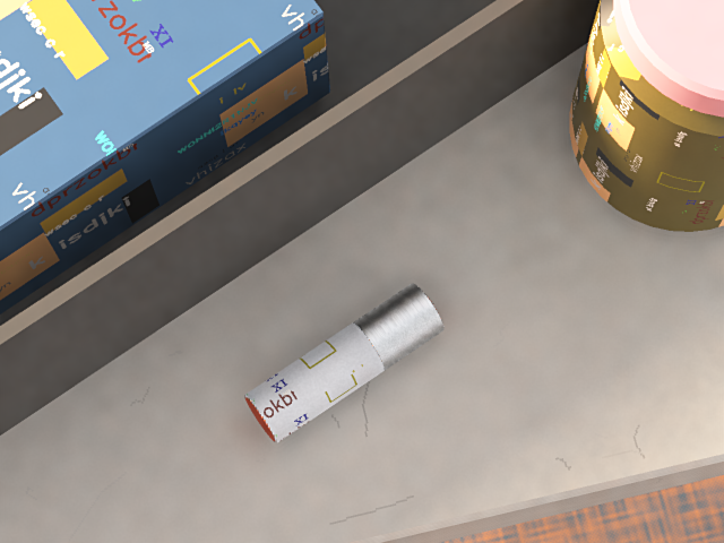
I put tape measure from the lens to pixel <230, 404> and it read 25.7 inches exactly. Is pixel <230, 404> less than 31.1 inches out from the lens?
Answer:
yes
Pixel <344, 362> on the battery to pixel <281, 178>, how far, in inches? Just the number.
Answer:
2.7
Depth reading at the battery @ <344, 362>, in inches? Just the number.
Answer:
25.1
